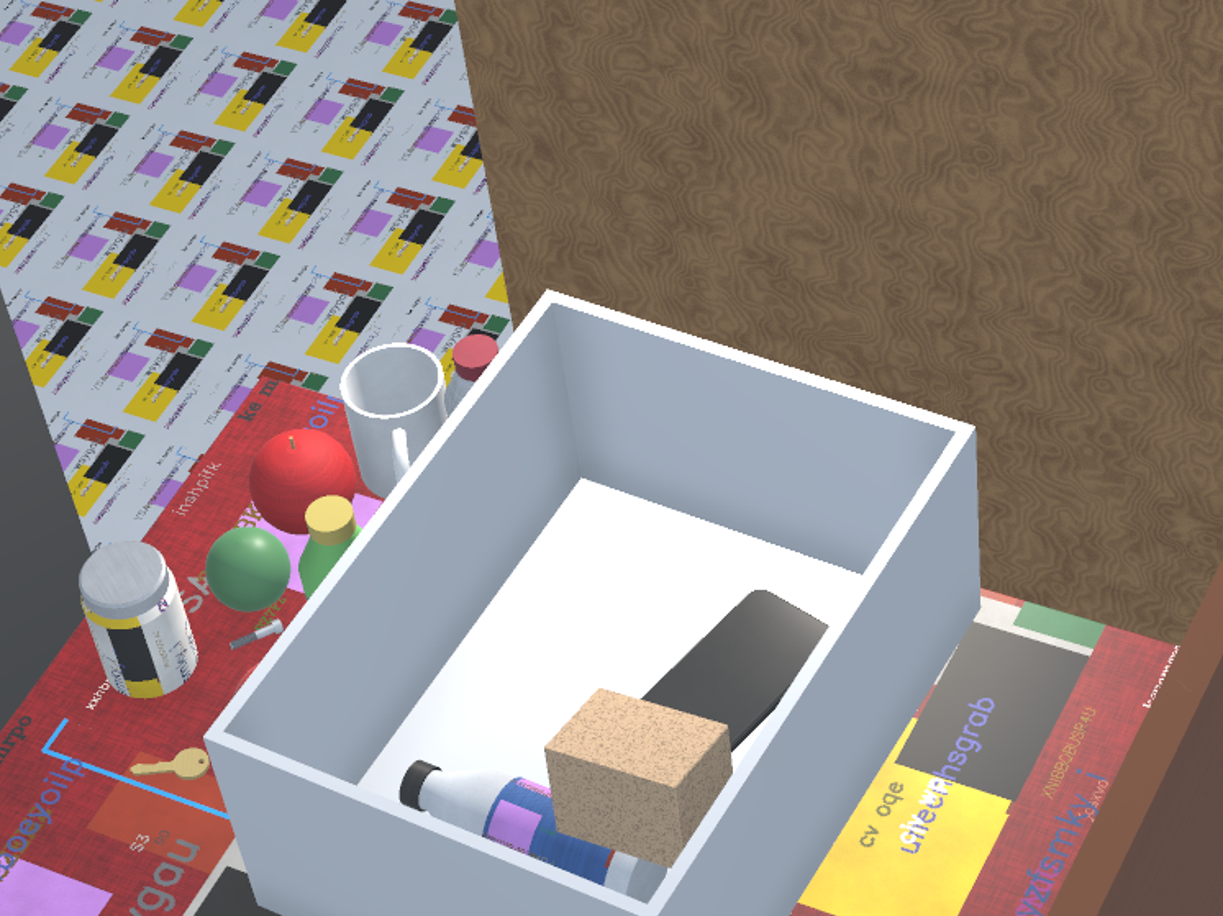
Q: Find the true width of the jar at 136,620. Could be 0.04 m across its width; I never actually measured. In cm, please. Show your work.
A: Distance from the camera: about 209.0 cm
Edge pixels: (93, 634), (181, 604)
Span in the image = sqrt((181 - 93)^2 + (634 - 604)^2) = 93 px
Focal length: about 3260 px
True span = distance from the camera * span in the image / focal length = 209.0 * 93 / 3260 = 6.0 cm
